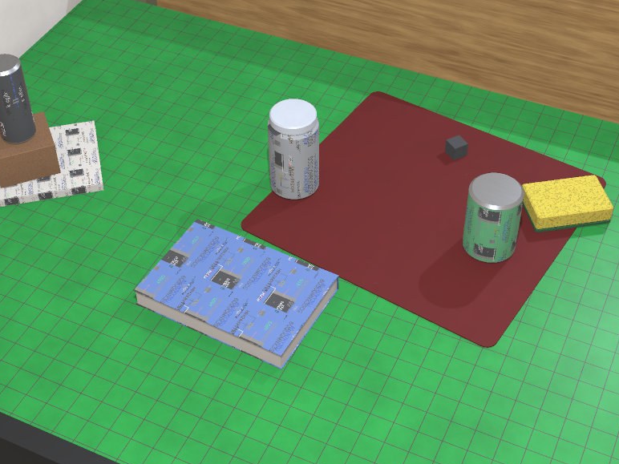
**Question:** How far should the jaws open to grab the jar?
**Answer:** Roughly 0.07m.

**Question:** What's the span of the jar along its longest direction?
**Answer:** It measures roughly 0.15m.

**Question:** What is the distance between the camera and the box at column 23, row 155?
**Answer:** Looks like 1.62m.

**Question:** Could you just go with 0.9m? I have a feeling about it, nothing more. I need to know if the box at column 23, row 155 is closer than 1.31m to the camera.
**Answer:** No.

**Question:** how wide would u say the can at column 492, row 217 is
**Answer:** I'd put it at 0.07m.

